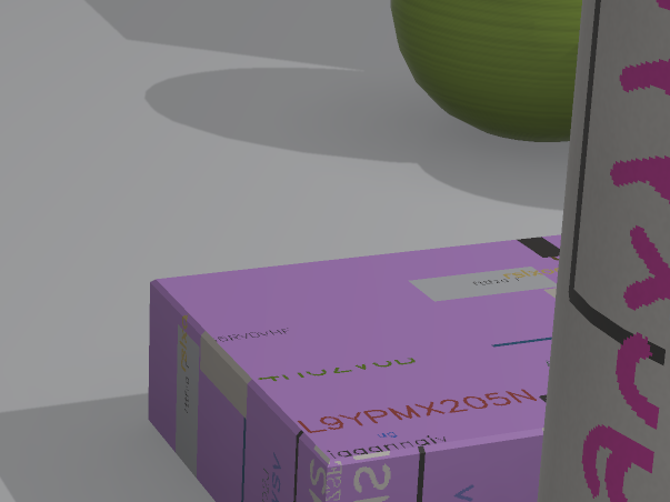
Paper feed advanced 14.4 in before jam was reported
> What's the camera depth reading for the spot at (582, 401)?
Measured from the camera, the spot at (582, 401) is 8.7 in away.
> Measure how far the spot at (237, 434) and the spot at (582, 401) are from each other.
Between the spot at (237, 434) and the spot at (582, 401), the distance is 4.7 in.
